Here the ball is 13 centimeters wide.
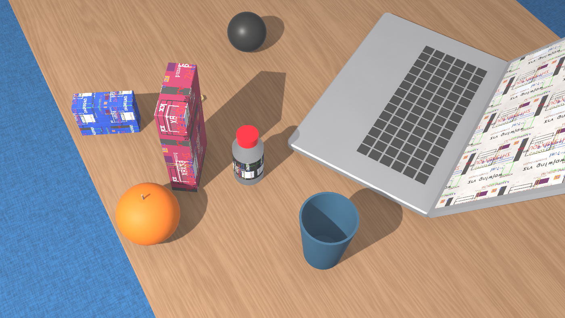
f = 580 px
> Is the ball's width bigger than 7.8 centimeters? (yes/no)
Yes
